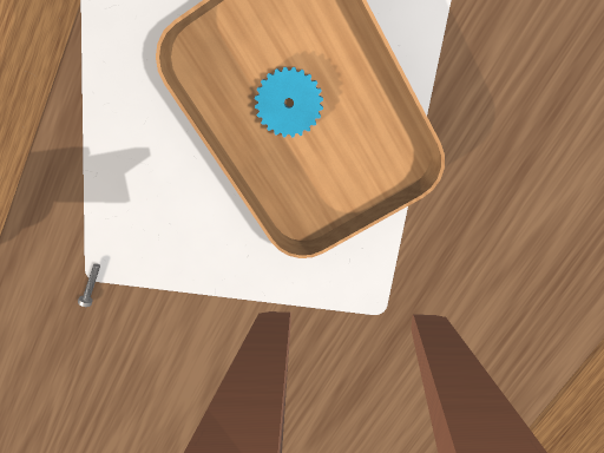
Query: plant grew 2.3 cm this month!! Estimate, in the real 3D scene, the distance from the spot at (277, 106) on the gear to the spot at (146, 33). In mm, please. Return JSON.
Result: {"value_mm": 109}
